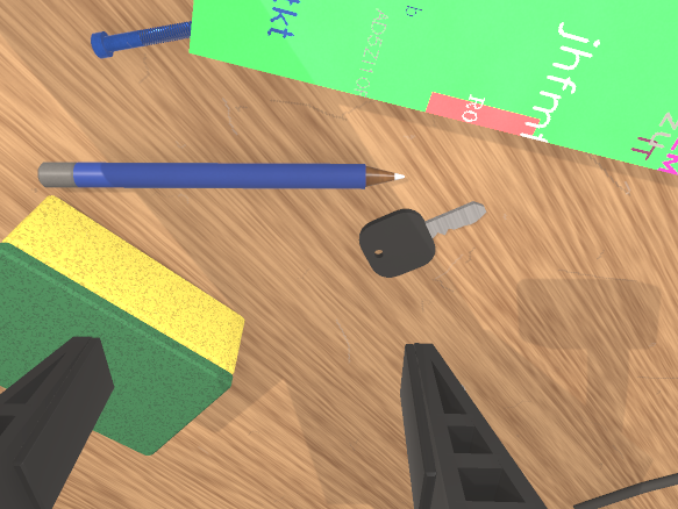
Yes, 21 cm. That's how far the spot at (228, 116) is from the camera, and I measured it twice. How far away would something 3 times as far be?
63 cm
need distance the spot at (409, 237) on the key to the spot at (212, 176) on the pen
9 cm
